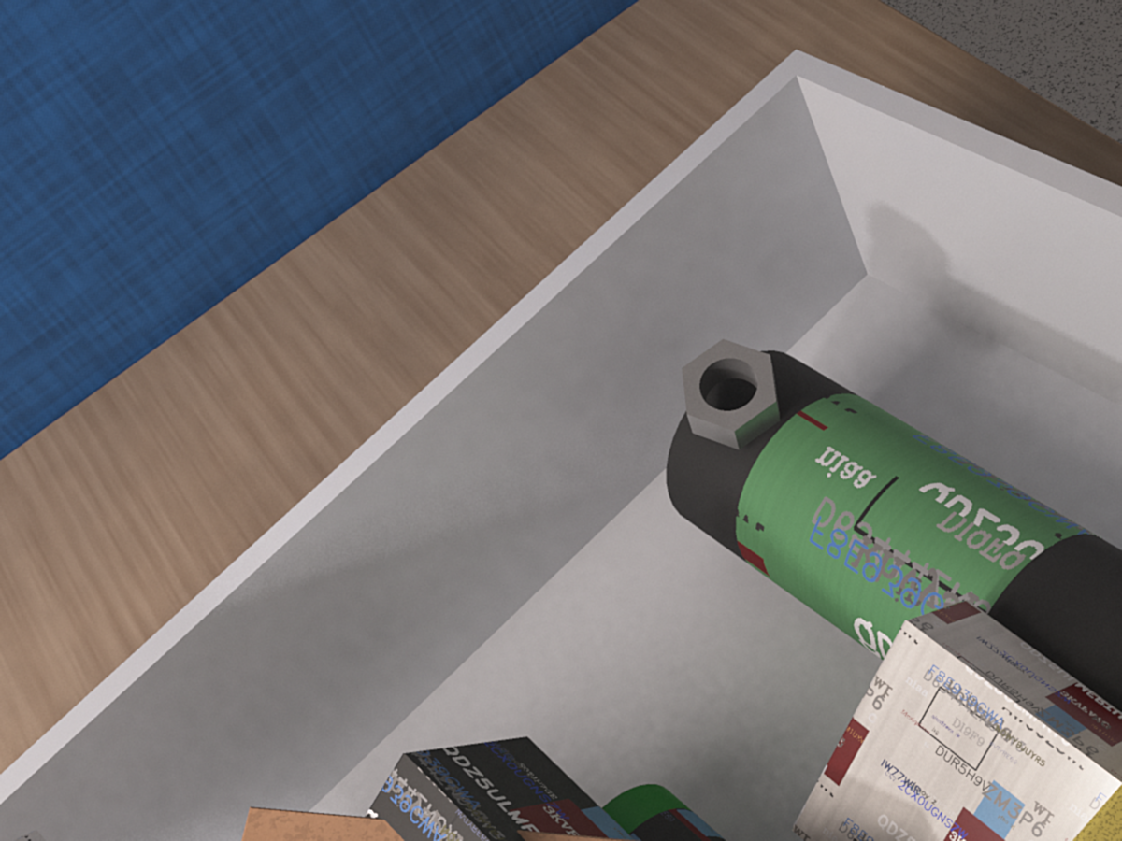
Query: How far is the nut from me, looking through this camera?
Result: 66.5 centimetres
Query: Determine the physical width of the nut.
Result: 3.2 centimetres
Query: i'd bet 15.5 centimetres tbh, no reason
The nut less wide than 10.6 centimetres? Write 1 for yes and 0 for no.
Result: 1
